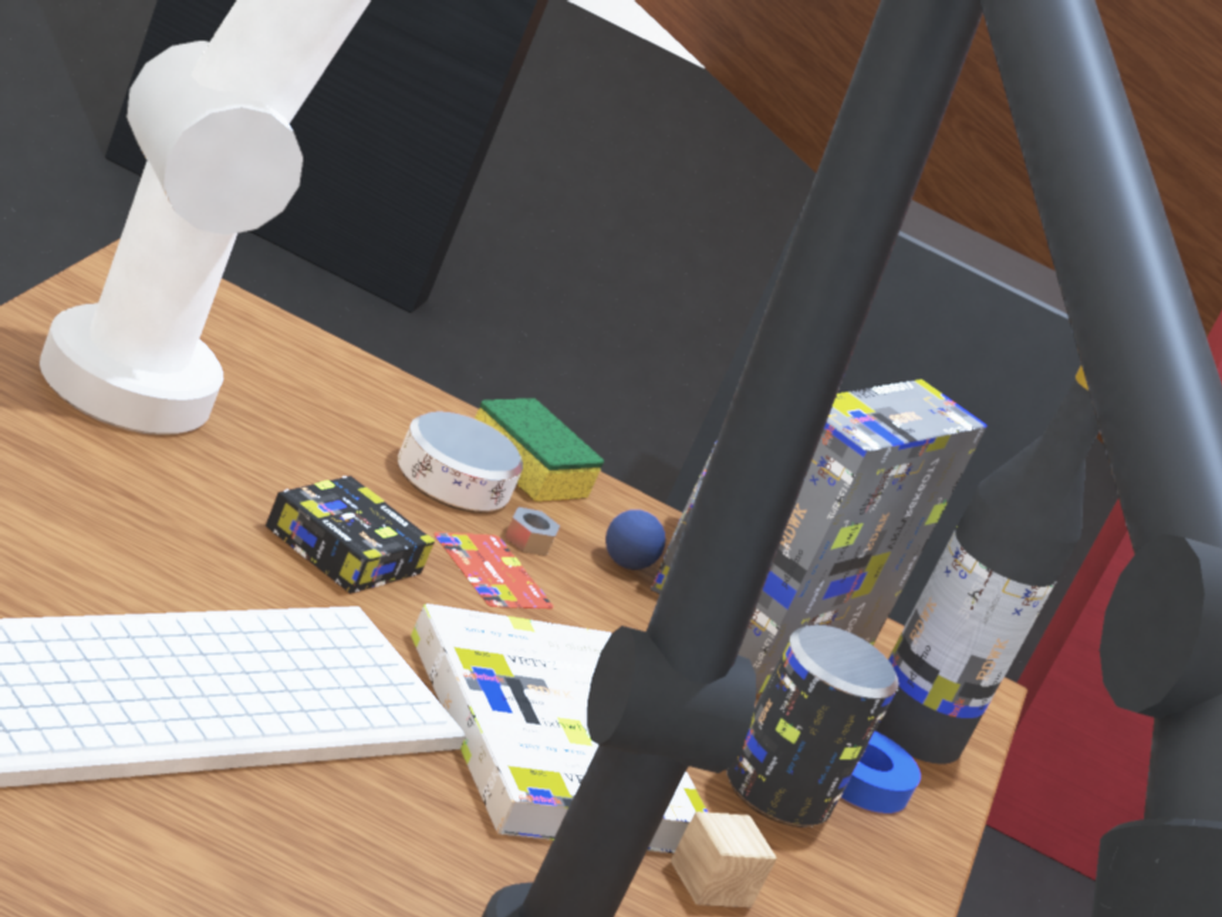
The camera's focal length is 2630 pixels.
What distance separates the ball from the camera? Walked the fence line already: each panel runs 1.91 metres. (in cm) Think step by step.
Actual size ≈ 4.1 cm
Edges: (606, 539), (664, 539)
Size in pixels = 664 - 606 = 58 px
Distance from the camera = focal length · actual size / size in pixels = 2630 · 4.1 / 58 = 185.9 cm
